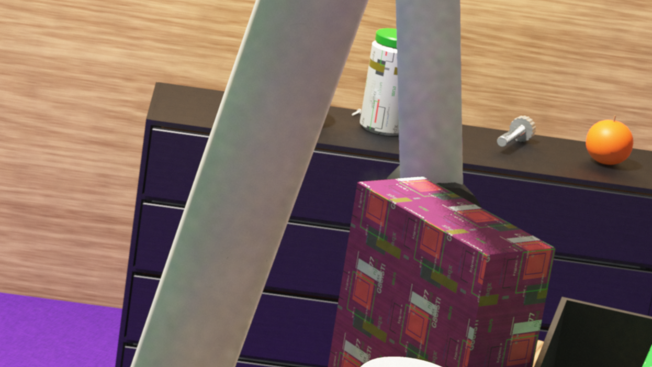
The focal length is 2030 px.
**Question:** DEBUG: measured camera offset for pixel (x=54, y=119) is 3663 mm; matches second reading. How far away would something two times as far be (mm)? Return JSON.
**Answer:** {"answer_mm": 7326}

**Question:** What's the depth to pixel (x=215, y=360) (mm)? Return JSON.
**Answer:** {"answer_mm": 1095}

